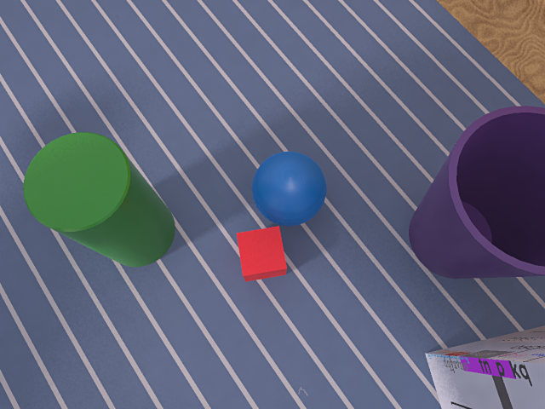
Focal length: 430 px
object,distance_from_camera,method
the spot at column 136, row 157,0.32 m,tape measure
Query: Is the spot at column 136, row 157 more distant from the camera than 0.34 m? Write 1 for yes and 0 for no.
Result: 0
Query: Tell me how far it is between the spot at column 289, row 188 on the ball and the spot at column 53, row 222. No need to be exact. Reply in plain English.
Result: I get 0.13 m.
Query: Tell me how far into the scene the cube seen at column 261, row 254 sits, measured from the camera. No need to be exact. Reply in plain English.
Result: Depth: 0.27 m.
